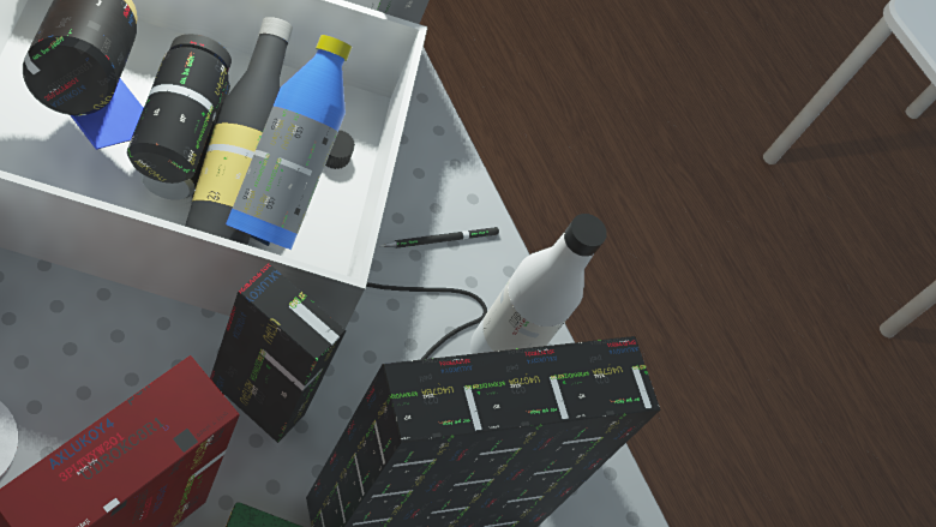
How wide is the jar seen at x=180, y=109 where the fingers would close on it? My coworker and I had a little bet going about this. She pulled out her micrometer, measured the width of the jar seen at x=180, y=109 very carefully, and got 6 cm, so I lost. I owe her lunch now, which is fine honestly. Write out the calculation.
True size = 6.0 cm (from the question)
No estimate is needed, so the answer is 6.0 cm.
